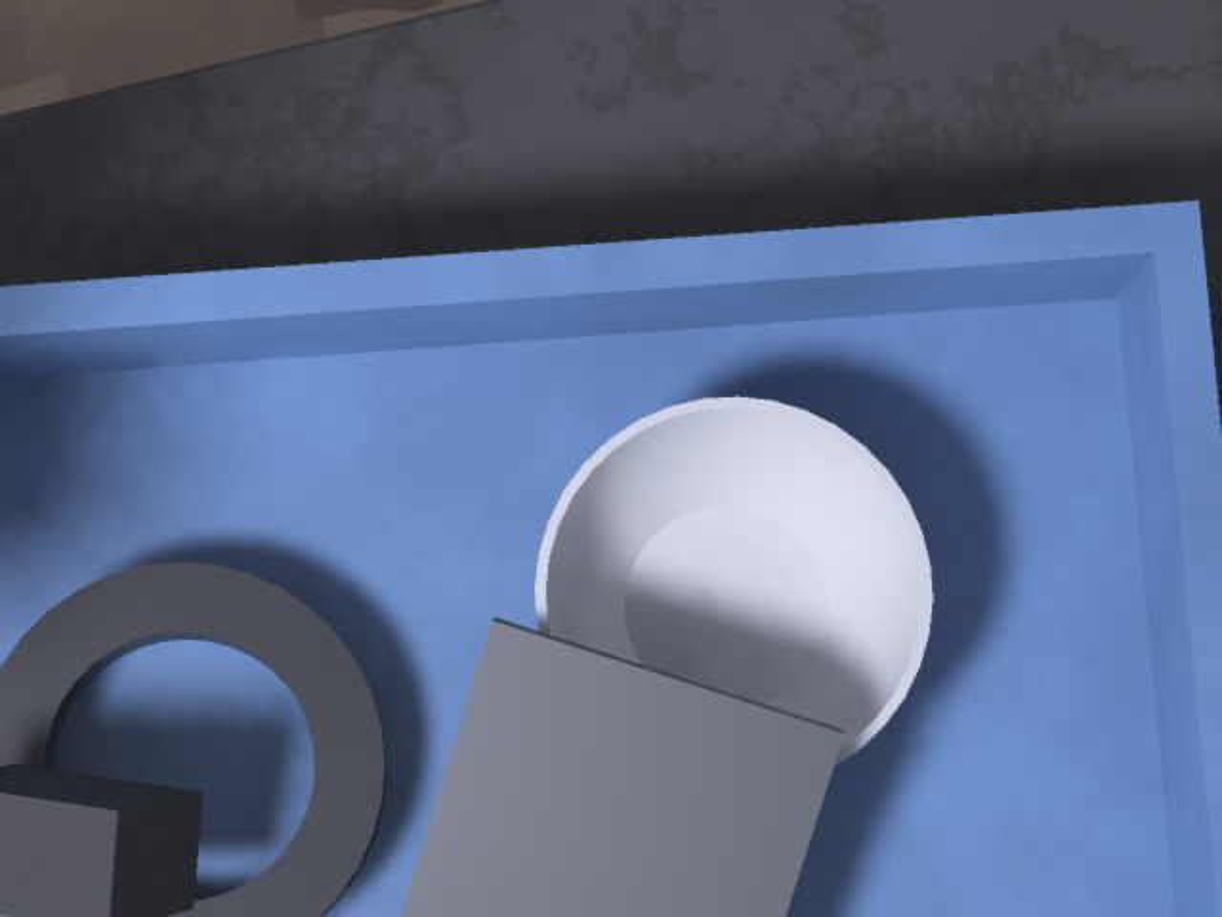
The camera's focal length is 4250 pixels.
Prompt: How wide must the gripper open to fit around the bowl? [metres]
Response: Probably around 0.108 m.

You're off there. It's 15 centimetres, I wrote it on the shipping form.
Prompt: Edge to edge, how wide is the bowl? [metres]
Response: You said it's 0.15 m.

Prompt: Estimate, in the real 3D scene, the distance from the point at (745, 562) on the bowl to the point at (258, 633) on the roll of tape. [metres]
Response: Straight line: 0.198 m.

